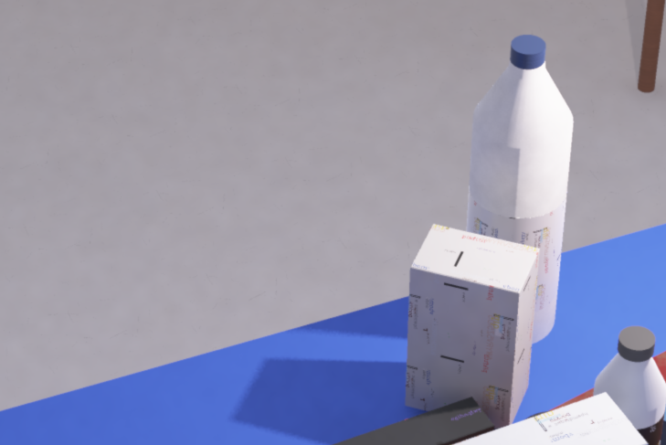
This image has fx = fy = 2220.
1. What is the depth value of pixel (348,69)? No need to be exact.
3.7 m
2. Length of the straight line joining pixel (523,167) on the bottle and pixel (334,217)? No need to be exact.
1.4 m
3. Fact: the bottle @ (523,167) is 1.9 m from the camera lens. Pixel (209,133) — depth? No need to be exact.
3.5 m
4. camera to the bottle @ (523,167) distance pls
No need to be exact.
1.9 m
